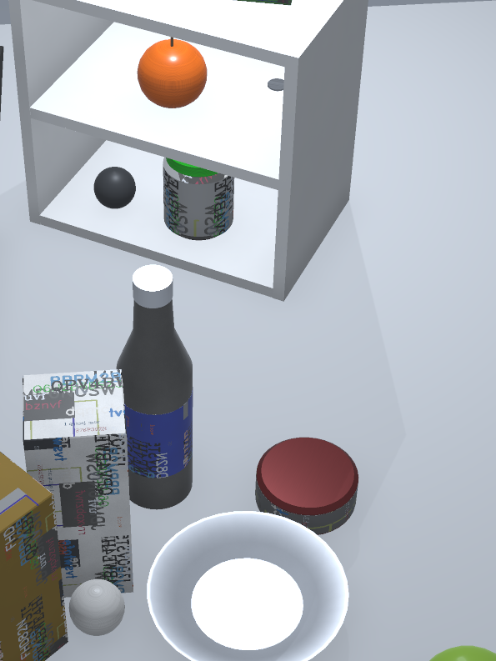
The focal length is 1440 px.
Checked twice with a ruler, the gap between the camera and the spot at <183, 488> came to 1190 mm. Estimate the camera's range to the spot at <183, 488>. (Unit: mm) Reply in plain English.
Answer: That's 1190 mm.
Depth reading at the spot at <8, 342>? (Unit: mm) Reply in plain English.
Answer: 1331 mm.
